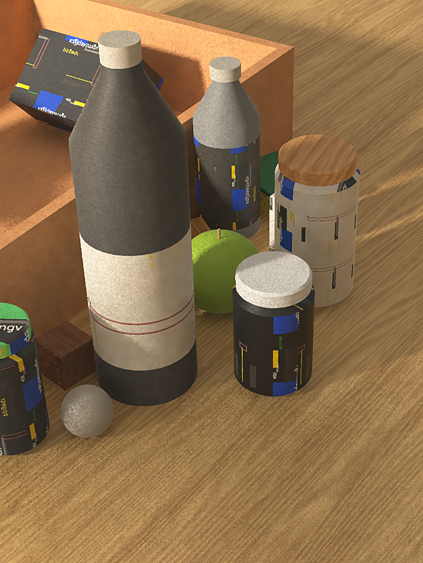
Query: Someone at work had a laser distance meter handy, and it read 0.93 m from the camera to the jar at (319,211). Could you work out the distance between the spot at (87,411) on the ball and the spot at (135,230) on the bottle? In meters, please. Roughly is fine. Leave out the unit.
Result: 0.16
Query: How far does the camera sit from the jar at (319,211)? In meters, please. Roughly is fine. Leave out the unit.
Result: 0.93
